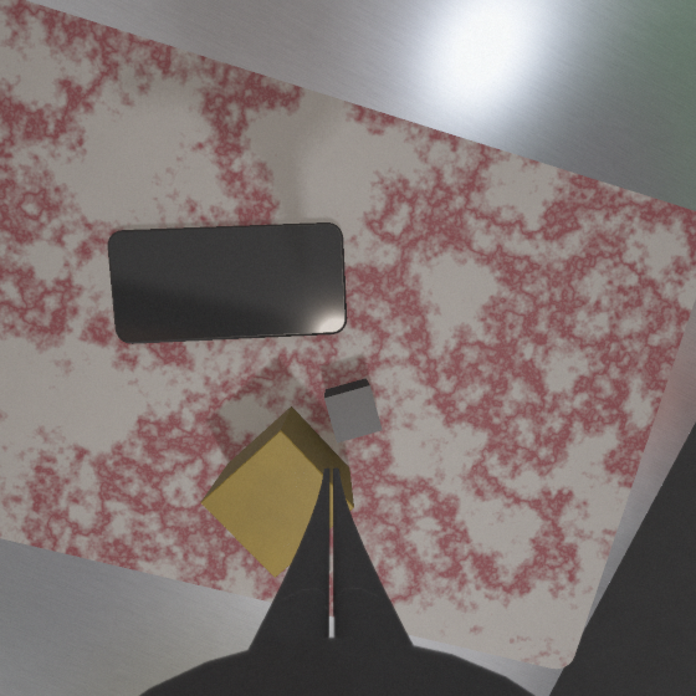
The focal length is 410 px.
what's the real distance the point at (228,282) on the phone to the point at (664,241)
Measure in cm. 30.4
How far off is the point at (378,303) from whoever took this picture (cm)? 28.1
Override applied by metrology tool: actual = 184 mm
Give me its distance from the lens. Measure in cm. 18.4
